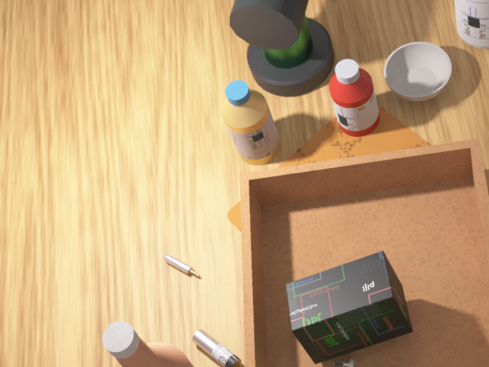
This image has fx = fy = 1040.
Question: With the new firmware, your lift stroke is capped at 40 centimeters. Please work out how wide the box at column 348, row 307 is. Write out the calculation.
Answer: Depth: about 117.4 cm
Opposite edges: (291, 326), (402, 289)
Size in the image = sqrt((402 - 291)^2 + (326 - 289)^2) = 117 px
Physical size = depth * size in the image / focal length = 117.4 * 117 / 1040 = 13.2 cm
